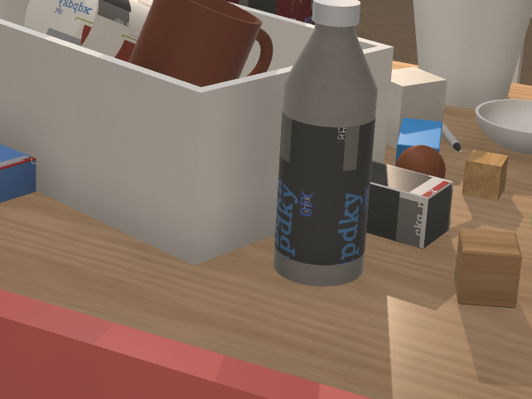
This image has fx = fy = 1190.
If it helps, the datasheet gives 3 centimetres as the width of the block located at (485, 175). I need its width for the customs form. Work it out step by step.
Actual span = 3.0 cm (your figure)
No estimate is needed, so the answer is 3.0 cm.
